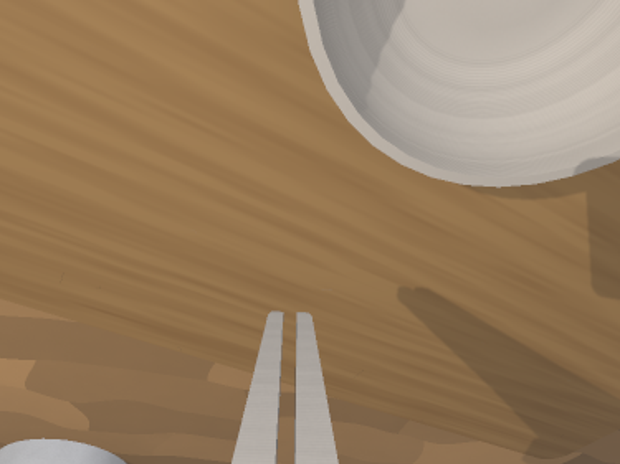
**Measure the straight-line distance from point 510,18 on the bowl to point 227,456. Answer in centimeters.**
29.1 centimetres

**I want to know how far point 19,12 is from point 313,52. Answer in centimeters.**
8.7 centimetres

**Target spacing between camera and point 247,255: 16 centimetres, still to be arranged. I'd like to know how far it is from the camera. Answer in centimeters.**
16.7 centimetres

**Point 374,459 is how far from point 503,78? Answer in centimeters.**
26.4 centimetres

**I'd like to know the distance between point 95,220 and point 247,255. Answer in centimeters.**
6 centimetres

